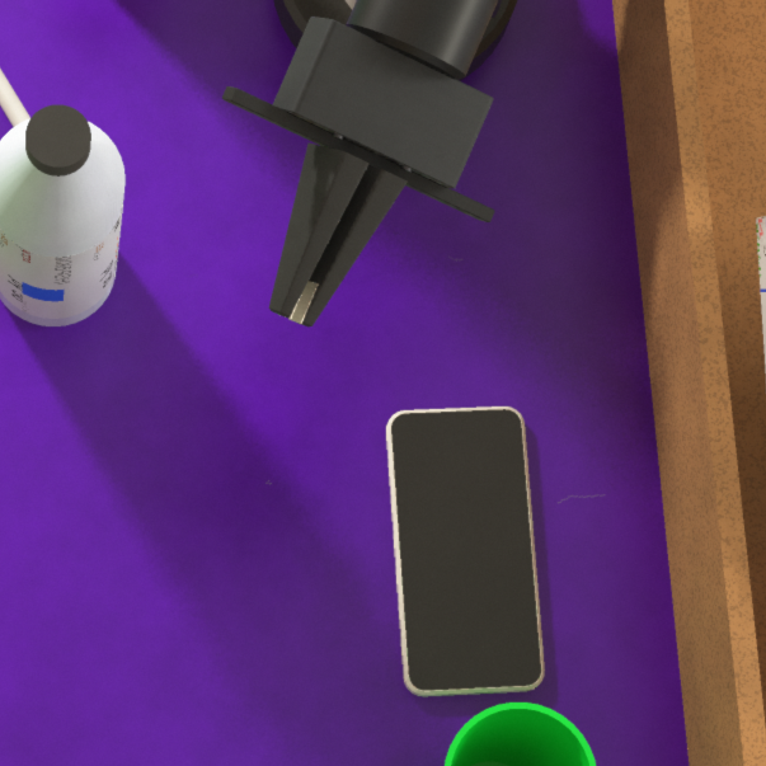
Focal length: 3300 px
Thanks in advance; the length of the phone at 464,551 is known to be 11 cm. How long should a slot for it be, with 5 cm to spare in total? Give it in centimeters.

It works out to 16 cm.

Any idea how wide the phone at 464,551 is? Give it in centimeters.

5 cm wide.

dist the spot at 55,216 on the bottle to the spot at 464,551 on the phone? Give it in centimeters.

Straight line: 22 cm.

